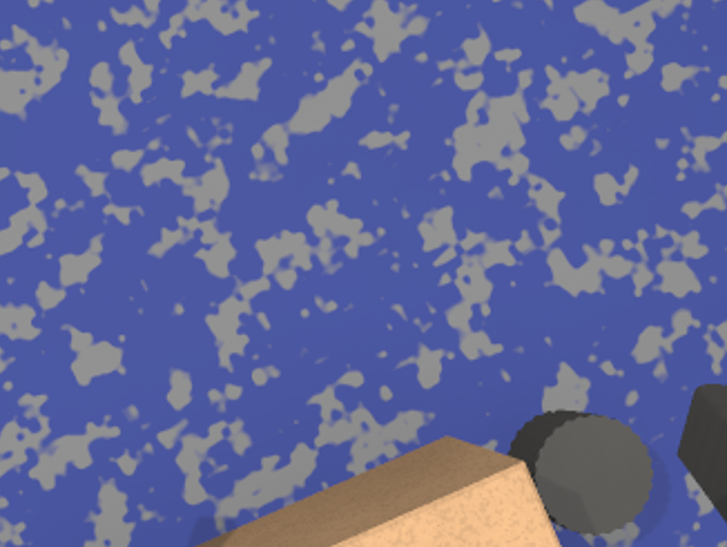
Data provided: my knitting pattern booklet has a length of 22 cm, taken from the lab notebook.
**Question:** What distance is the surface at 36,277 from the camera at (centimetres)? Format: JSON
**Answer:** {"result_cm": 20.3}

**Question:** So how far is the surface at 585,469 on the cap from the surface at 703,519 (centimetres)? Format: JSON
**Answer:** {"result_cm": 3.9}

